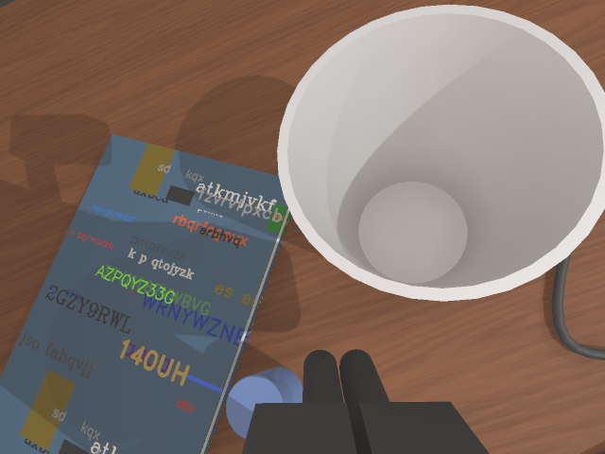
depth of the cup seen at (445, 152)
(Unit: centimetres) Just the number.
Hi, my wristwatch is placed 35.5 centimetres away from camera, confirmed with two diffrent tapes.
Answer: 16.8
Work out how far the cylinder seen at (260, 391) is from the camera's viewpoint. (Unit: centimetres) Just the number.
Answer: 15.5
